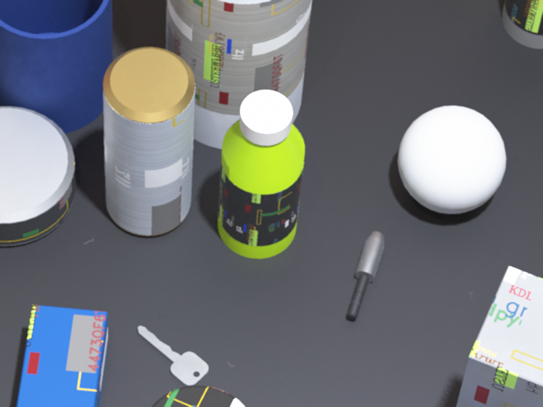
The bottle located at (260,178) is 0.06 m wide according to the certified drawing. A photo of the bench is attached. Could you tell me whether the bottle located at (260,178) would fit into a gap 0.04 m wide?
No.
